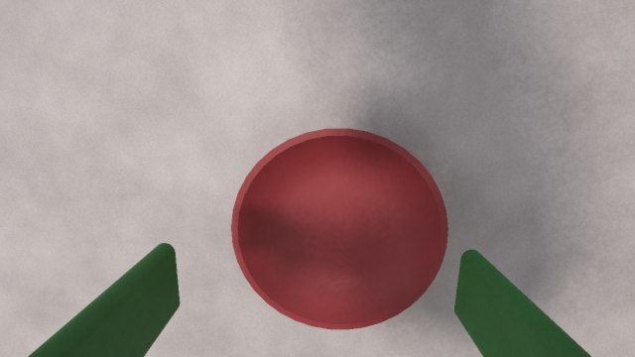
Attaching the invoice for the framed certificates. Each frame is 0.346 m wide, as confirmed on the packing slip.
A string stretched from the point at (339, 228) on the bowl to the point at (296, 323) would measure 0.062 m.
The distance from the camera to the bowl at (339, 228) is 0.154 m.
